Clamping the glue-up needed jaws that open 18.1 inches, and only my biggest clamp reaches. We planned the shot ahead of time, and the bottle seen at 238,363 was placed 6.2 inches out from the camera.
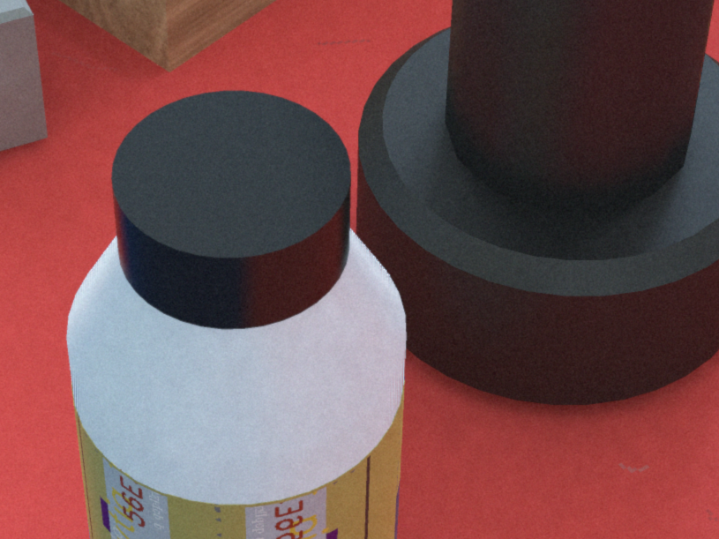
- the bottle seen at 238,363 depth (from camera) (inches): 6.2
